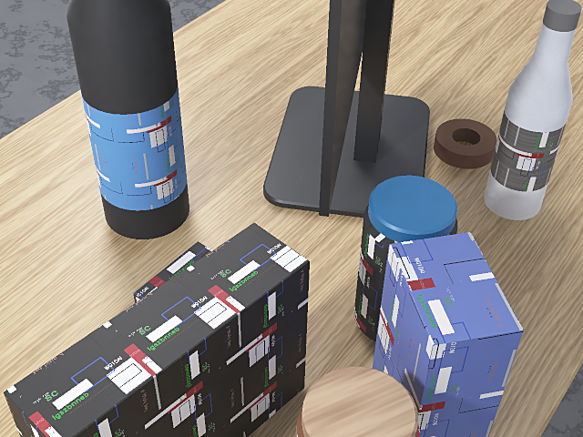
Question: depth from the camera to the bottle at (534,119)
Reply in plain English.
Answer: Approximately 77.2 cm.

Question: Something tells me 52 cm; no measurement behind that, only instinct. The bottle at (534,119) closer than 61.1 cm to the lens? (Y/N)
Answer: N.

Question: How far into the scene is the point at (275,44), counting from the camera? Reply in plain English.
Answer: Roughly 110.6 cm from the viewpoint.

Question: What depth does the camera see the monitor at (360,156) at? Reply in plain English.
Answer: Roughly 90.6 cm from the viewpoint.

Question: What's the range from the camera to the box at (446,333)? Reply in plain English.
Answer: Roughly 54.7 cm from the viewpoint.

